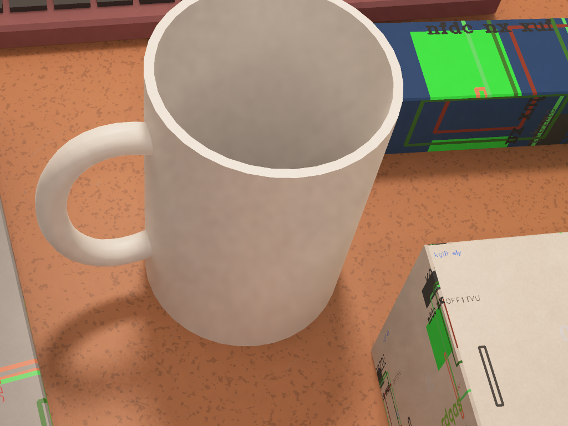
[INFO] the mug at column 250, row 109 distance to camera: 33.8 cm
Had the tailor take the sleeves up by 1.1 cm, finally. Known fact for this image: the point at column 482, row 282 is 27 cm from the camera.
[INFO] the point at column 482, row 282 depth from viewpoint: 27 cm
